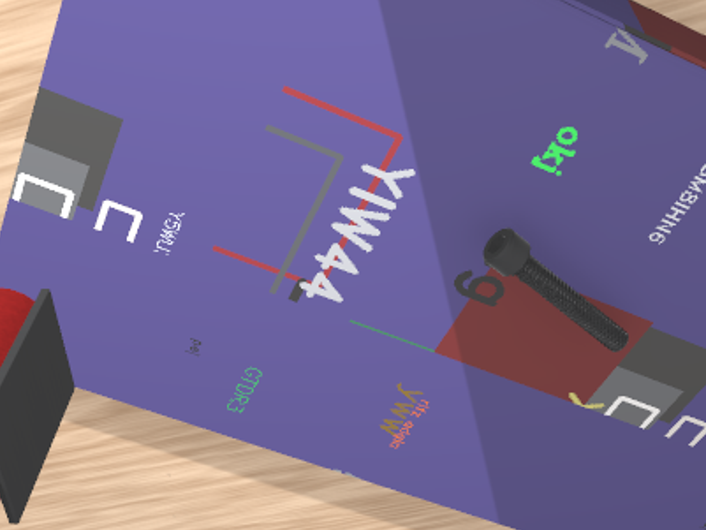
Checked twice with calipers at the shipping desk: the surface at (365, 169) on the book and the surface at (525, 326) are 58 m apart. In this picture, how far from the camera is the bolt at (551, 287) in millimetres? Approx. 204 mm
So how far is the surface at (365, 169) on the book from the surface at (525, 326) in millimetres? It looks closer to 58 mm, so I'd double-check that 58 m.
